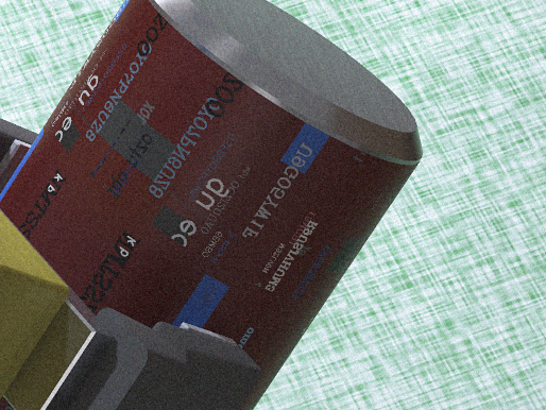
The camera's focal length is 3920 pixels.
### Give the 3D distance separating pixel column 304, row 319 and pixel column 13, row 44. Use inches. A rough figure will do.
20 in.

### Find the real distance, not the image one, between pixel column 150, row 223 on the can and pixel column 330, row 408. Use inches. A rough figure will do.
17 in.

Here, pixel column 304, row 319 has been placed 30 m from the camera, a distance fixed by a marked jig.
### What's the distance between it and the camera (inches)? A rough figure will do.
It looks closer to 30 in, so I'd double-check that 30 m.

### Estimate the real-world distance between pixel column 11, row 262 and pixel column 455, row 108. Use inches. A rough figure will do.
22 in.

